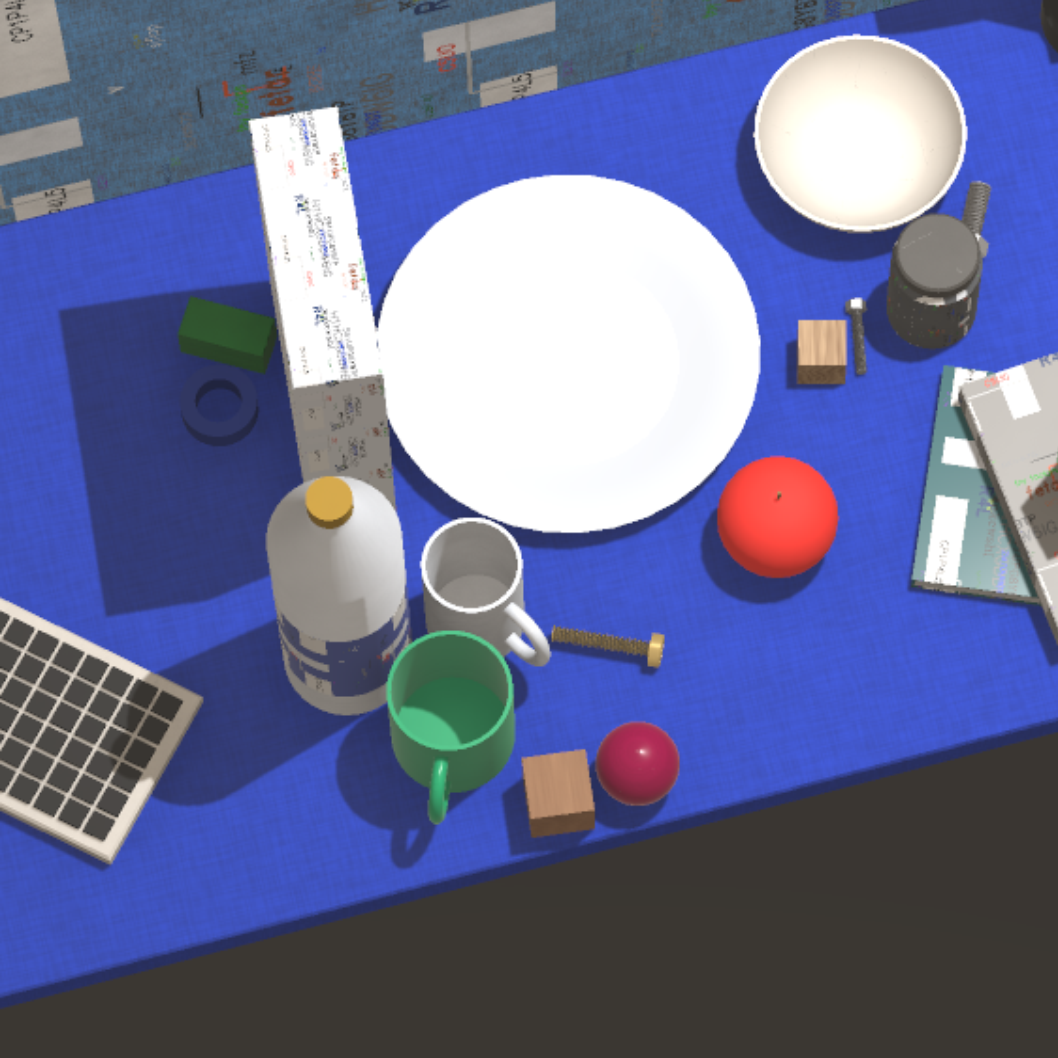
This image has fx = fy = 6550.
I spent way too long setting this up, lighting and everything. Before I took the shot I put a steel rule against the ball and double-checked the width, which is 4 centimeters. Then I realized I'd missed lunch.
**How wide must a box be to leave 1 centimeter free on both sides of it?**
That comes to 6 centimeters.

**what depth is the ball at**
Depth: 331 centimeters.

